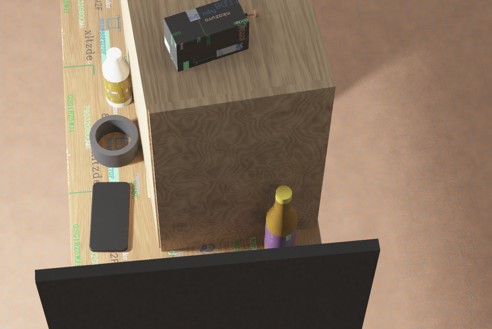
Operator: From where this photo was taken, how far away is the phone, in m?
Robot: Depth: 2.53 metres.
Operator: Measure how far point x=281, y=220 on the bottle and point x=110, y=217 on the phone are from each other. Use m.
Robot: 0.38 metres or so.
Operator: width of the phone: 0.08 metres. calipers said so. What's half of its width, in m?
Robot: Going by the figure you gave, it's 0.04 metres.
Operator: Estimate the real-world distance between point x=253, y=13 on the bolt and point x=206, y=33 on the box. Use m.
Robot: 0.15 metres
